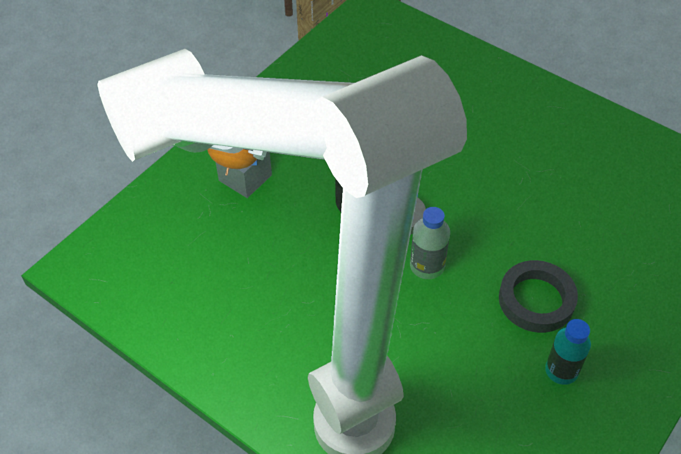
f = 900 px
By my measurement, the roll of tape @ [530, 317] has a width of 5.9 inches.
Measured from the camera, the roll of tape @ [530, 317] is 68.7 inches away.
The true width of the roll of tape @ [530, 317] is 5.9 inches.
